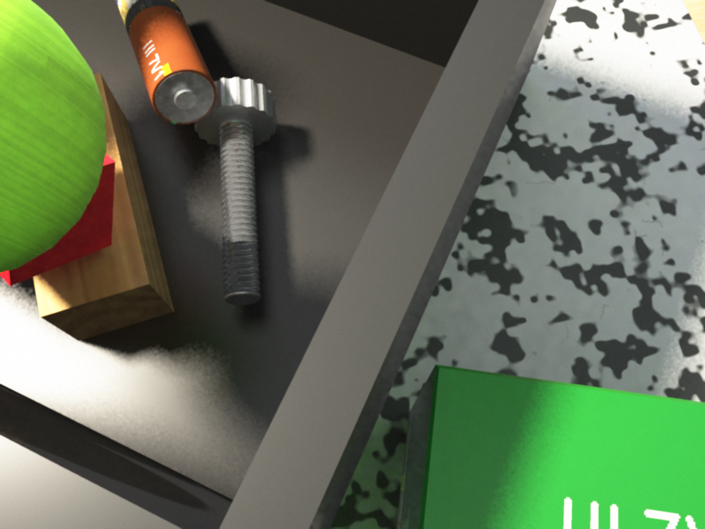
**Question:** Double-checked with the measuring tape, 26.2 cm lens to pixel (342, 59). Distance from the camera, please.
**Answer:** 26.2 cm.

